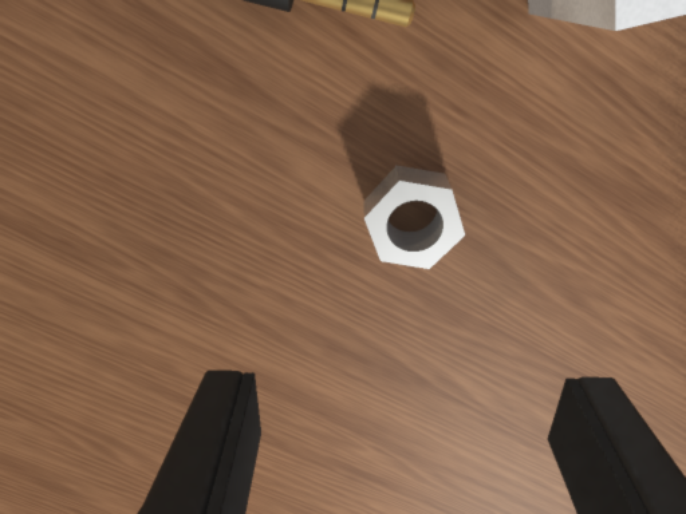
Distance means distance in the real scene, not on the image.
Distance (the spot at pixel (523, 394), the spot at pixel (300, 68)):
14.1 centimeters.
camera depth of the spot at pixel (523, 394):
19.2 centimeters.
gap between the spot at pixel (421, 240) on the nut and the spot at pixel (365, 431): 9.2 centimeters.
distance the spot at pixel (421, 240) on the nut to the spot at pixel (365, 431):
9.2 centimeters.
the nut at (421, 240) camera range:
15.5 centimeters.
